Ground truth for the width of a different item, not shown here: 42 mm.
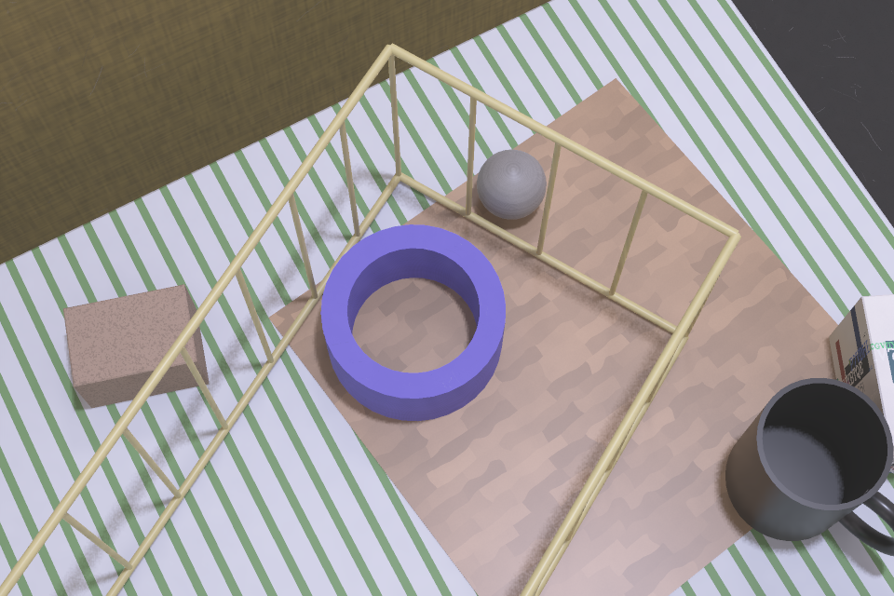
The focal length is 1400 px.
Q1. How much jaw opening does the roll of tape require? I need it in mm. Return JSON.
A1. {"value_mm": 104}

